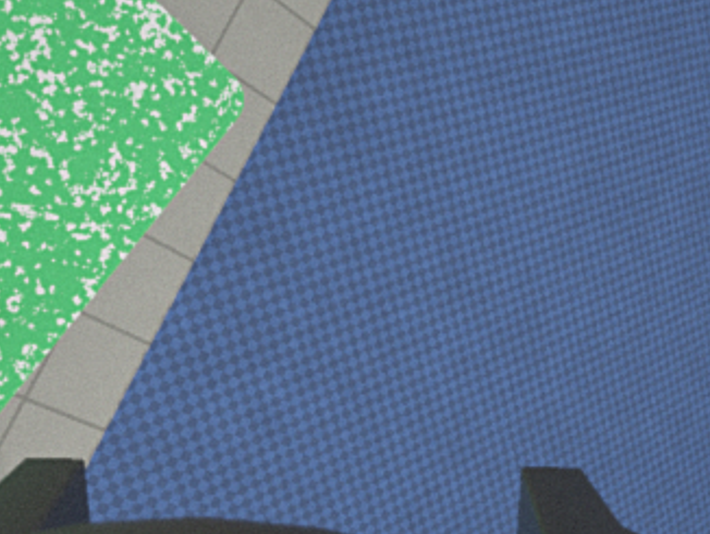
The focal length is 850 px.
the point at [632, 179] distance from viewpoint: 1.634 metres
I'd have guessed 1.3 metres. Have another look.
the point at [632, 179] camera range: 1.634 metres
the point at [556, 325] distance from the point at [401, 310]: 0.343 metres
